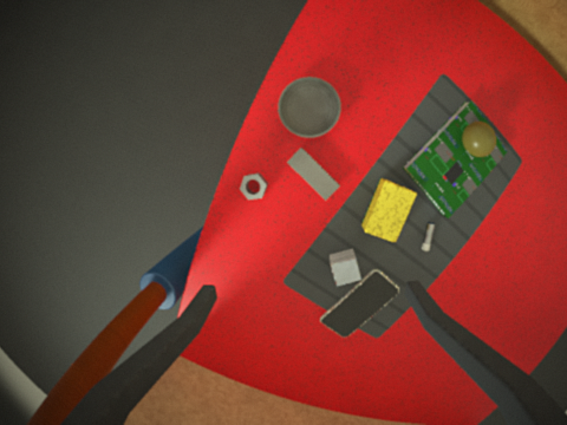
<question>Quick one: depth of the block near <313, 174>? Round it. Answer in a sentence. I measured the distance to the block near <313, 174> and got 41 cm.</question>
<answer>The distance between the lens and the block near <313, 174> is 41 cm.</answer>
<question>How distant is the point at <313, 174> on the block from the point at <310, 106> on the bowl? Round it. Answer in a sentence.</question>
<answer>Measured point to point, the point at <310, 106> on the bowl and the point at <313, 174> on the block are 11 cm apart.</answer>
